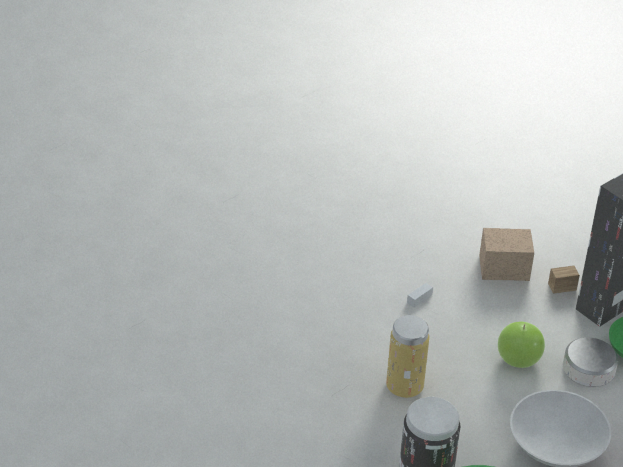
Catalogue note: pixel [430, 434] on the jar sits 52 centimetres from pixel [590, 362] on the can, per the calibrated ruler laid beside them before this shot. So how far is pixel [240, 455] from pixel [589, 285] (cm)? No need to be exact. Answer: 91 centimetres
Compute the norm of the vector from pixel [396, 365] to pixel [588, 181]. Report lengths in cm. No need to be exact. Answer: 95 centimetres
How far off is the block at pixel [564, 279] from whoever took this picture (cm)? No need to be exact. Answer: 356 centimetres
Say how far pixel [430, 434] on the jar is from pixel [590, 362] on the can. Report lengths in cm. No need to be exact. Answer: 52 centimetres
